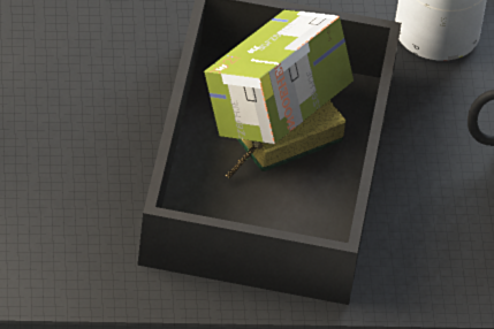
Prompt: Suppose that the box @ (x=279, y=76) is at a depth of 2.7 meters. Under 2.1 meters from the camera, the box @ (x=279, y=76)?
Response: nope

